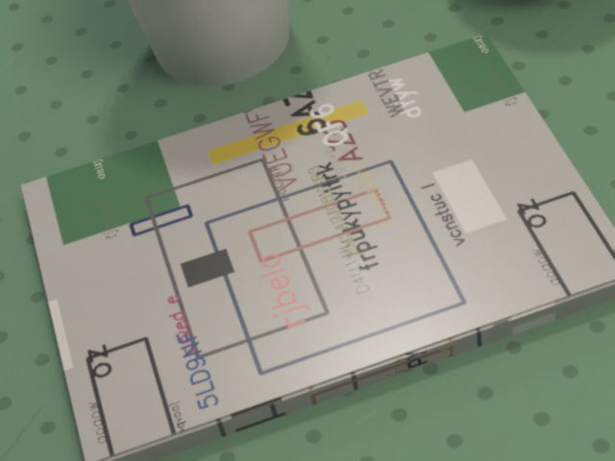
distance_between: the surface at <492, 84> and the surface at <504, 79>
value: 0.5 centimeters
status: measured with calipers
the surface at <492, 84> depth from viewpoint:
48.4 centimeters.
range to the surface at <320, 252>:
44.2 centimeters.
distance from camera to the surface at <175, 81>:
52.4 centimeters.
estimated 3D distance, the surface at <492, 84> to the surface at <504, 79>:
0.5 centimeters.
